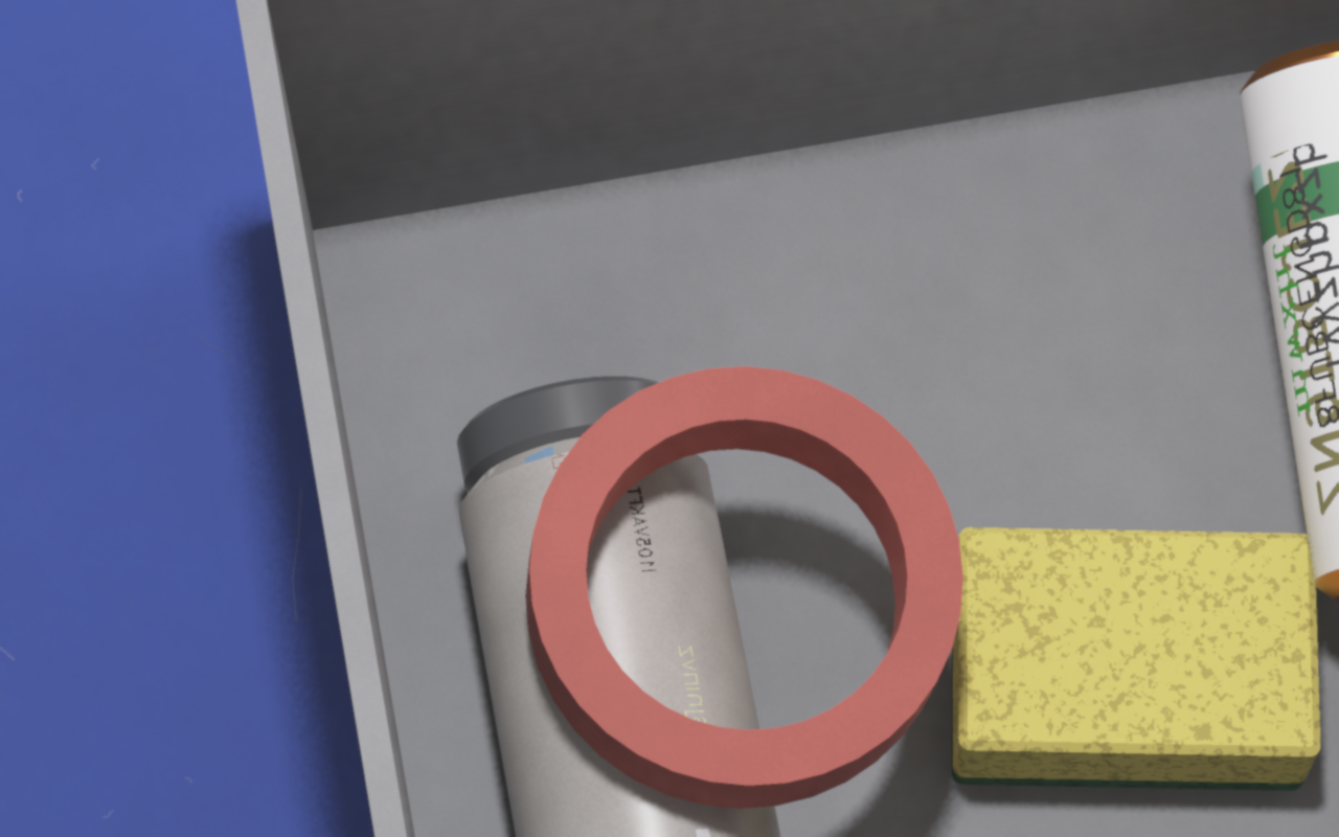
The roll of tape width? 102 mm.
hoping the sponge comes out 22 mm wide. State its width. 90 mm.
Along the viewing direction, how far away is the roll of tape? 1085 mm.
